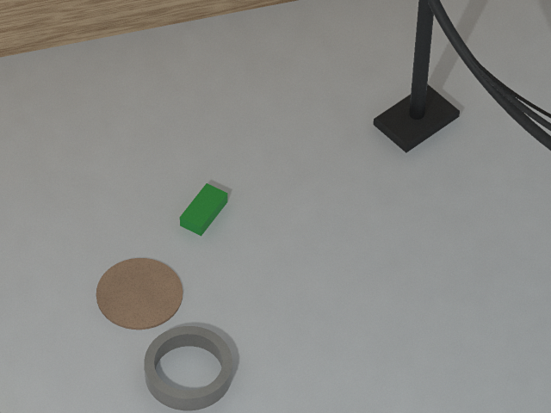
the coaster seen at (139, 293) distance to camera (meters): 2.75
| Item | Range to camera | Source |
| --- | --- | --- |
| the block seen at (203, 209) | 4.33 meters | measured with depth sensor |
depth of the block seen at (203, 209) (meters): 4.33
